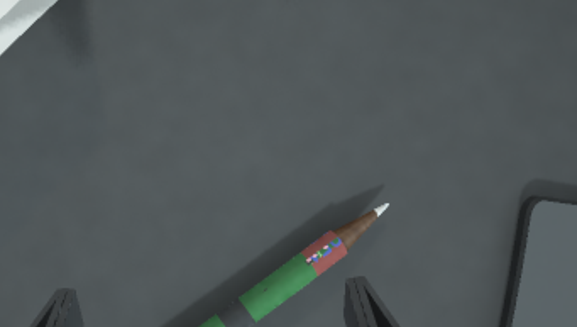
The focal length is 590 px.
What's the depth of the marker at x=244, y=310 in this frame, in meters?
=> Roughly 0.219m from the viewpoint.
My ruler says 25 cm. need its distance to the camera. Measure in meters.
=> The camera is 0.25m from the marker at x=244, y=310.
